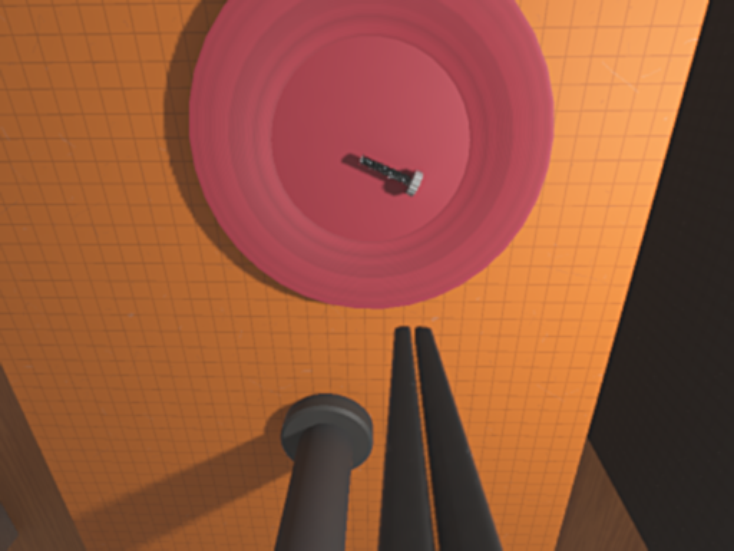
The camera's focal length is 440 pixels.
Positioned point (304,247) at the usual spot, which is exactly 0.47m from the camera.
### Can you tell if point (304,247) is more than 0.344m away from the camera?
yes

